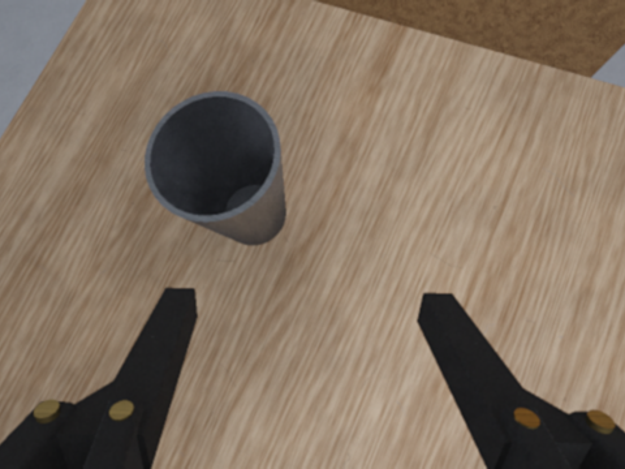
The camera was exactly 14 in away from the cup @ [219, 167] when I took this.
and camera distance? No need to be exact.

14 in

